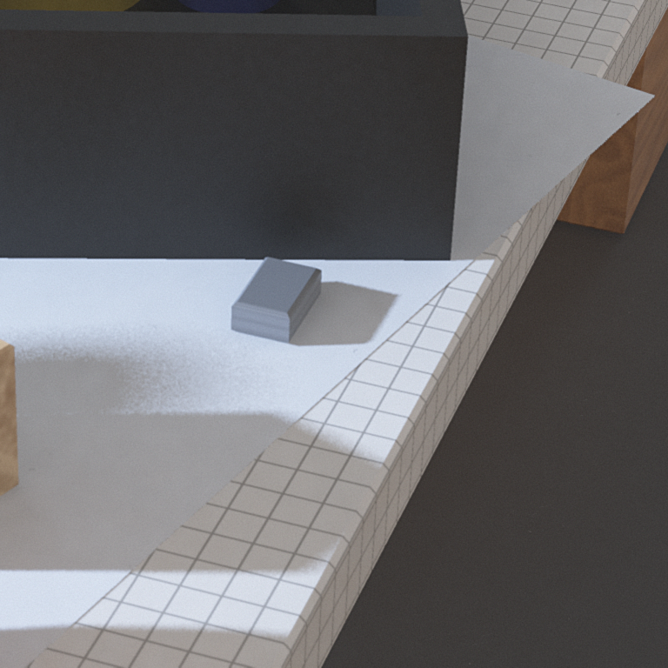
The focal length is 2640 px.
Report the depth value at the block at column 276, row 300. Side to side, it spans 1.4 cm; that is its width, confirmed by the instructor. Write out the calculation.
True size ≈ 1.4 cm (as stated)
Edges: (249, 282), (304, 318)
Size in pixels = √((304 − 249)² + (318 − 282)²) = 66 px
Depth = focal length × true size / size in pixels = 2640 × 1.4 / 66 = 56.0 cm
